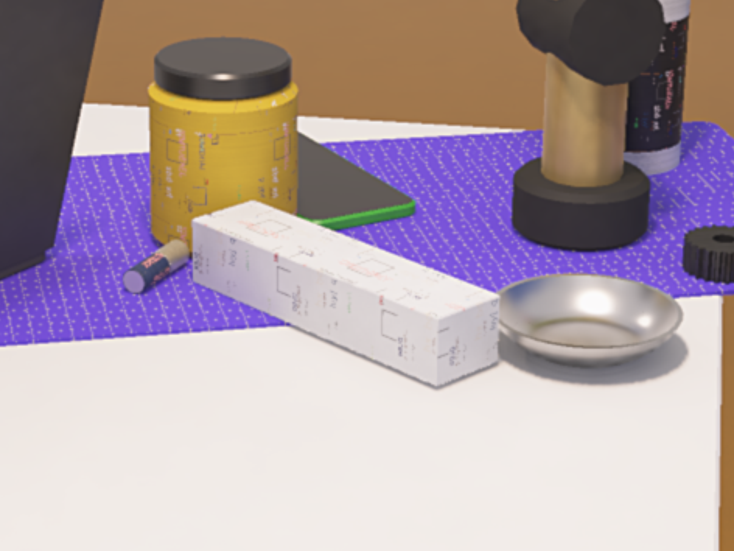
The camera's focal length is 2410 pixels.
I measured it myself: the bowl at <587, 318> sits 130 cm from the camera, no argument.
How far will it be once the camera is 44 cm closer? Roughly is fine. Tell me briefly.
It works out to 86 cm.

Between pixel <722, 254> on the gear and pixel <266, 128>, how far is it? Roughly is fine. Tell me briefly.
26 cm

